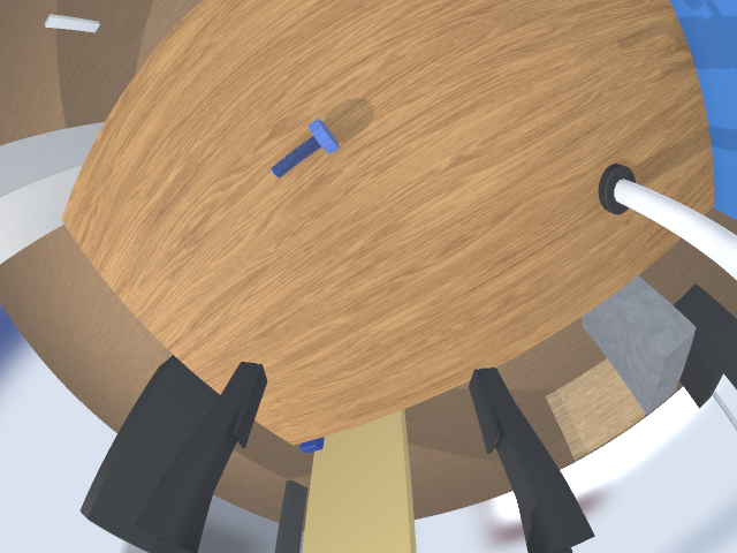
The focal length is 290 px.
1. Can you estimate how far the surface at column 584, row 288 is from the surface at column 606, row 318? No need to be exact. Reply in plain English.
The Euclidean distance from the surface at column 606, row 318 to the surface at column 584, row 288 measures 94 cm.
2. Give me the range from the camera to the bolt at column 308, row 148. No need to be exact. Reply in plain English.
In camera coordinates, the bolt at column 308, row 148 has a depth of 34 cm.
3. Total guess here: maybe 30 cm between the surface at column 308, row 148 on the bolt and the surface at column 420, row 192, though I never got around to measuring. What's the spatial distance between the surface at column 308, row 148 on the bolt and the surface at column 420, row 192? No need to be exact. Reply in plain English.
The Euclidean distance from the surface at column 308, row 148 on the bolt to the surface at column 420, row 192 measures 17 cm.
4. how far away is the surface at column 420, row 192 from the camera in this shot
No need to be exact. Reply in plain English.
The distance from the camera to the surface at column 420, row 192 is 39 cm.
